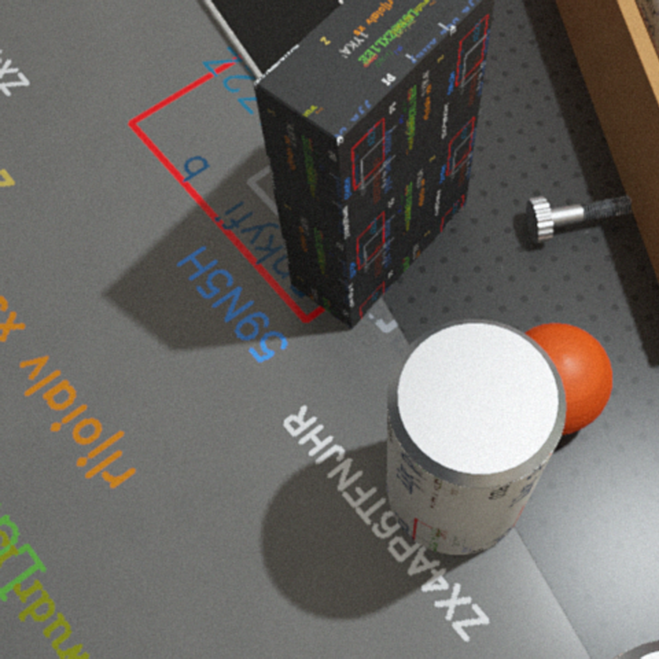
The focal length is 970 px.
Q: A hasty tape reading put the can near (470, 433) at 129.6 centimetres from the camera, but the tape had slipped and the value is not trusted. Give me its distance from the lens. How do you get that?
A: Actual size ~ 6.2 cm
Edges: (387, 436), (559, 436)
Size in the image = 559 - 387 = 172 px
Distance = focal length * actual size / size in the image = 970 * 6.2 / 172 = 35.0 cm
